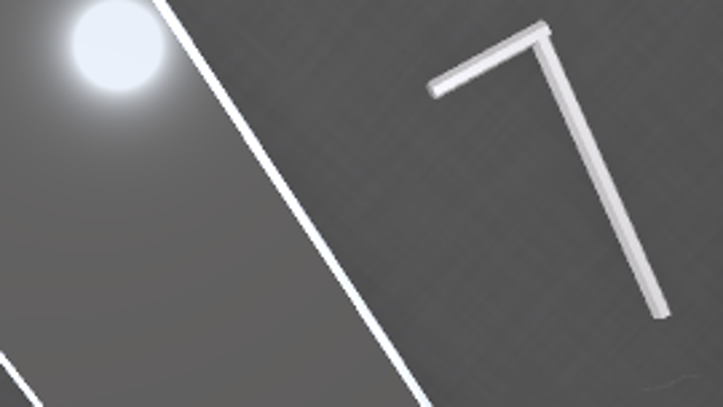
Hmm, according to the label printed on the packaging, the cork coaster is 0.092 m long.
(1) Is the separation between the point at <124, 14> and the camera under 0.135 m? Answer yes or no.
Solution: No.
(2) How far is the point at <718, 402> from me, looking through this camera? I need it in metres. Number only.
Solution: 0.239
